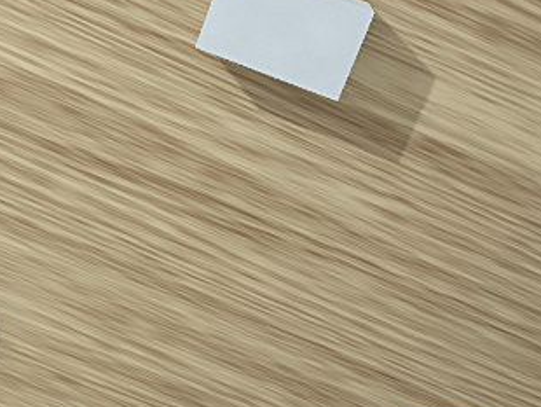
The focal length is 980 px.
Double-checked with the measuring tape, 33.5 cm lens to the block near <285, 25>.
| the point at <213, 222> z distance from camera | 38.5 cm. |
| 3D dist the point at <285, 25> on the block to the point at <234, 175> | 6.9 cm. |
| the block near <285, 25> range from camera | 33.5 cm. |
